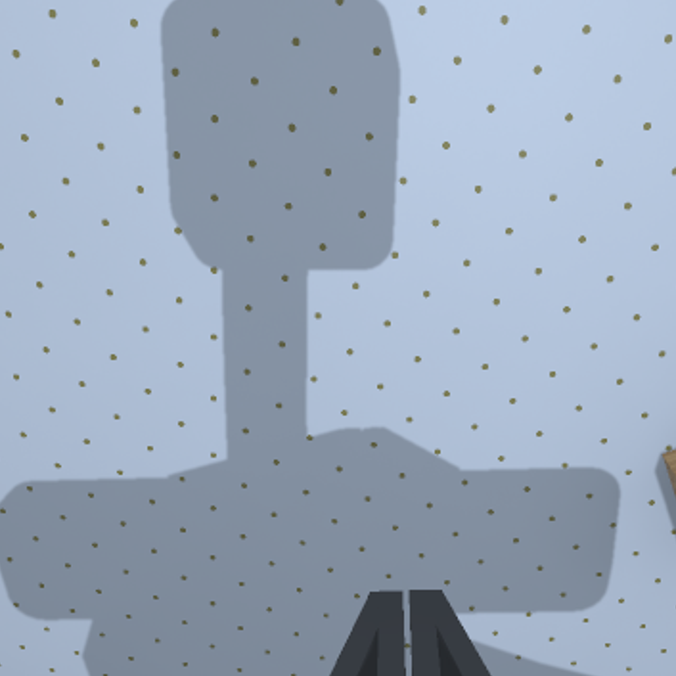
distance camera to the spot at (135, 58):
16.4 cm
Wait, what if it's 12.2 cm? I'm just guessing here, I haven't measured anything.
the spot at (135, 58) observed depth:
16.4 cm
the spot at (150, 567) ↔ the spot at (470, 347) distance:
11.2 cm
